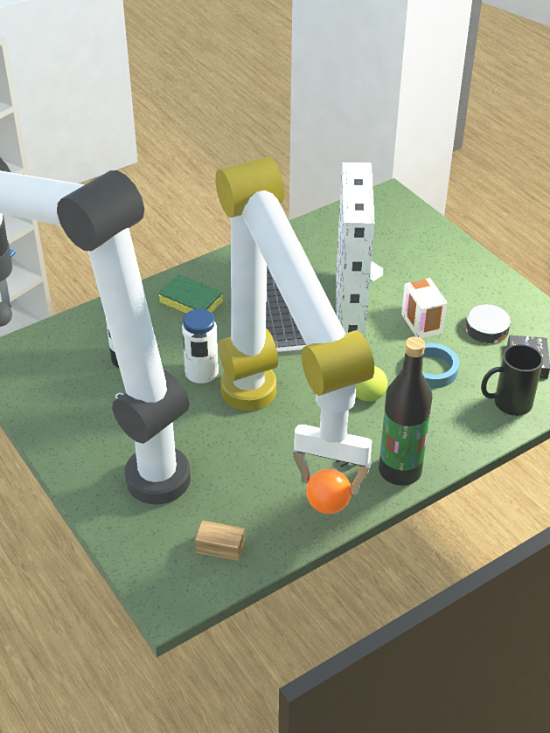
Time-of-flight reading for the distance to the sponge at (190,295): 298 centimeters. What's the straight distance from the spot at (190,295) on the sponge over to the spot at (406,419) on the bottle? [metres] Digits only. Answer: 0.81
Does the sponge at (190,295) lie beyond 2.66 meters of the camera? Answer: yes
